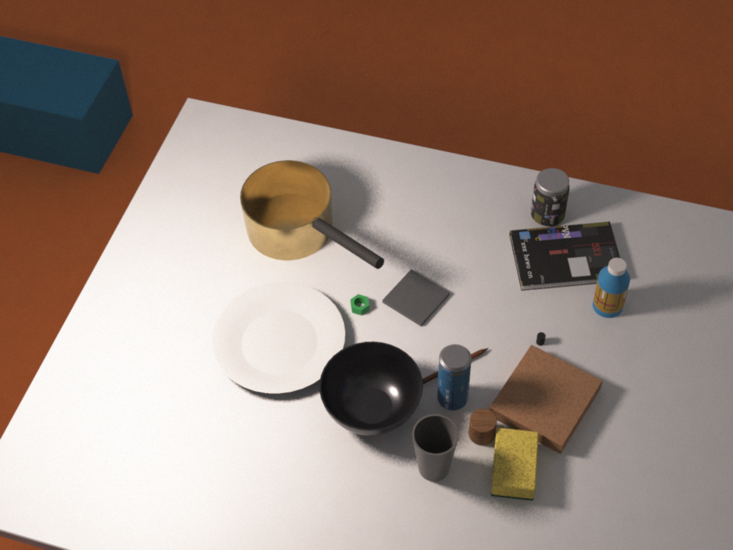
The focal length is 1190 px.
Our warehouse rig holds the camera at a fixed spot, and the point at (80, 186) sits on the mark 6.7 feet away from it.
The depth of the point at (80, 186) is 6.7 feet.
